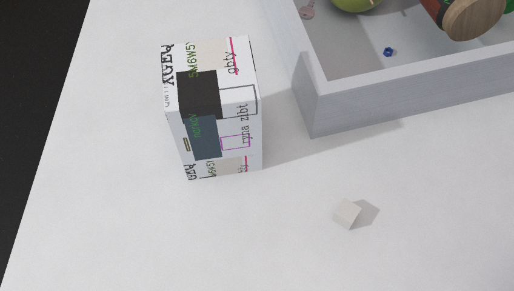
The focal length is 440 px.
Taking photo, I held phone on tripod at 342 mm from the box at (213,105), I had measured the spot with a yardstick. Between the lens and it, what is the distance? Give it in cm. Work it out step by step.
Distance ≈ 34.2 cm, as given
No estimate is needed, so the answer is 34.2 cm.
